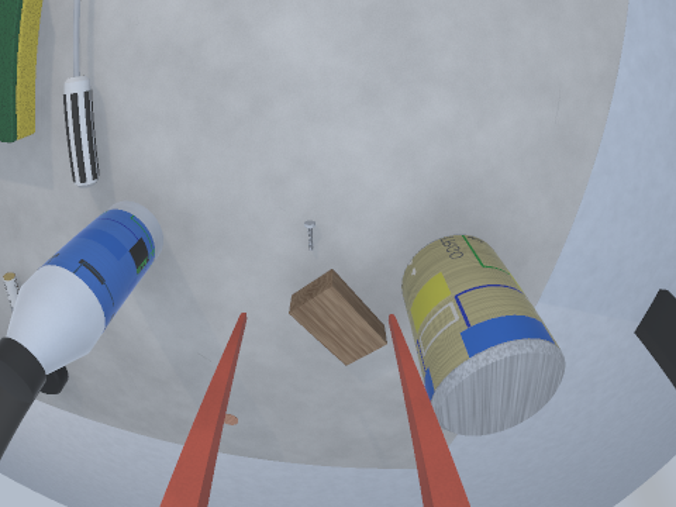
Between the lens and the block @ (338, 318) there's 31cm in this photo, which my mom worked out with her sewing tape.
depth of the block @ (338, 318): 31cm
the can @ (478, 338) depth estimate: 19cm
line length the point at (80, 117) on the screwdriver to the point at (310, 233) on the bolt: 21cm
